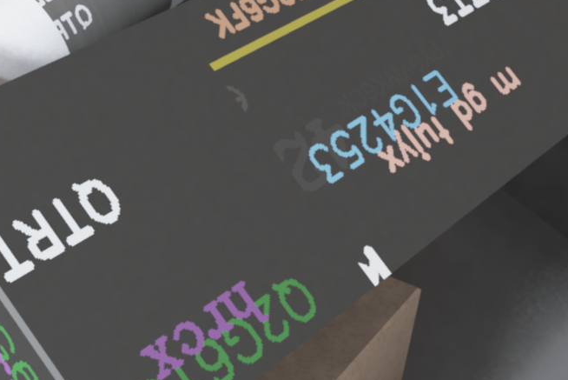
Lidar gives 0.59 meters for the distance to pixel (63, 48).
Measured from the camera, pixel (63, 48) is 0.59 meters away.
